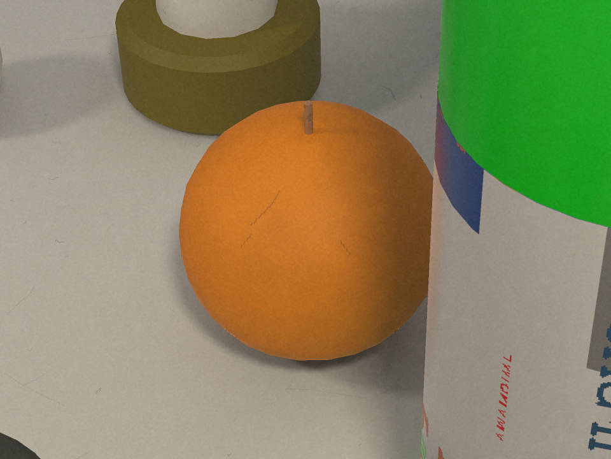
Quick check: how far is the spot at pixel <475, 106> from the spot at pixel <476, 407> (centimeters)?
Looks like 7.3cm.

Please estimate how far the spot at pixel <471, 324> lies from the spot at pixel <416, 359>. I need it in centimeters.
Estimated: 15.5cm.

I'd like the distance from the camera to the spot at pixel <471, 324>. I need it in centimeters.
Close to 28.5cm.

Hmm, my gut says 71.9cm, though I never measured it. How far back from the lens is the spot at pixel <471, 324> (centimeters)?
That's 28.5cm.

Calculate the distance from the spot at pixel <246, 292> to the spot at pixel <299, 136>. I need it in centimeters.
Around 4.7cm.

